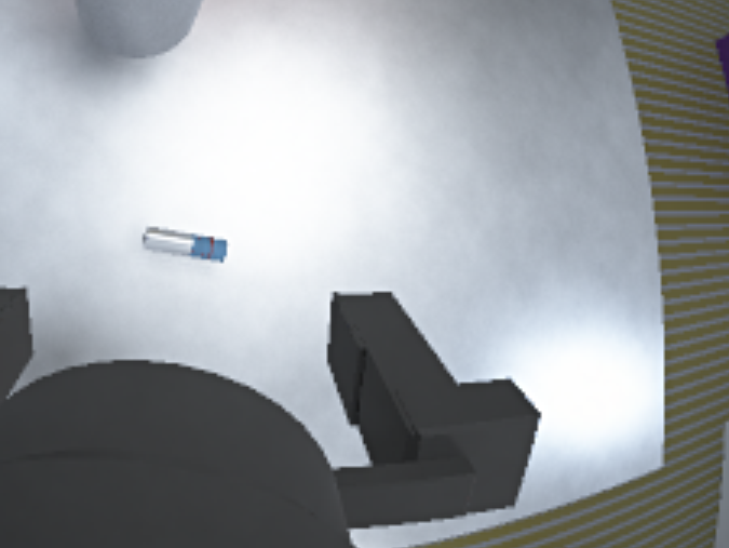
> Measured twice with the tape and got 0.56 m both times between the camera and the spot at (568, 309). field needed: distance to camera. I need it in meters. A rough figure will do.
0.56
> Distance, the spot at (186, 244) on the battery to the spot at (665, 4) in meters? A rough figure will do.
2.51
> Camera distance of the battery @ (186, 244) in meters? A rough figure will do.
0.4
